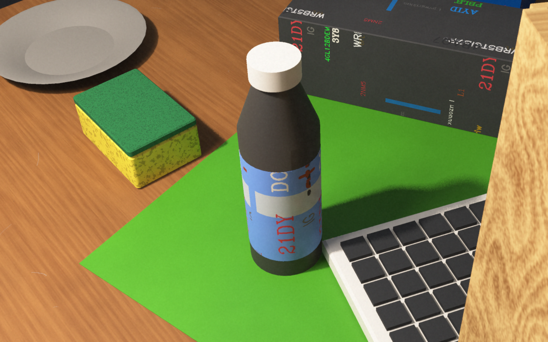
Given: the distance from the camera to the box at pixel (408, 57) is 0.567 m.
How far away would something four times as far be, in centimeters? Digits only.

226.8

